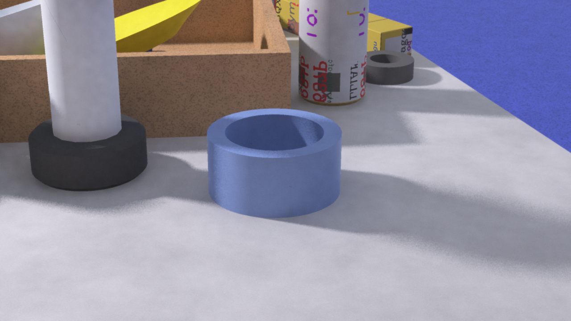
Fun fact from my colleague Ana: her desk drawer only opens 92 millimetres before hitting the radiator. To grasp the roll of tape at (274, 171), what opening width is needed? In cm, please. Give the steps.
Distance from the camera ~ 73.4 cm
Endpoints: (208, 163), (340, 163)
Size in the image = 340 - 208 = 132 px
Focal length ~ 980 px
Actual size = distance from the camera * size in the image / focal length = 73.4 * 132 / 980 = 9.9 cm
